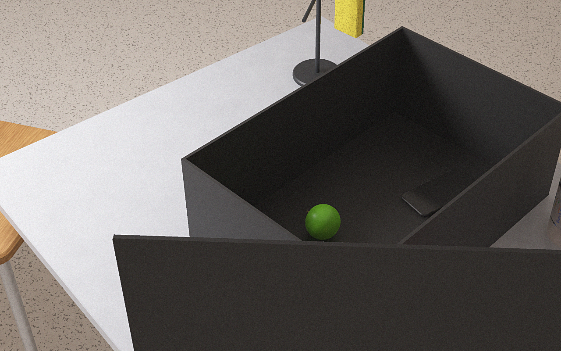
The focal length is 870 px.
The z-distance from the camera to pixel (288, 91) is 2.02 m.
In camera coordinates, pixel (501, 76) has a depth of 1.679 m.
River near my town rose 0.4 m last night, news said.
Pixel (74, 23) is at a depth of 3.432 m.
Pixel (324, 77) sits 1.688 m from the camera.
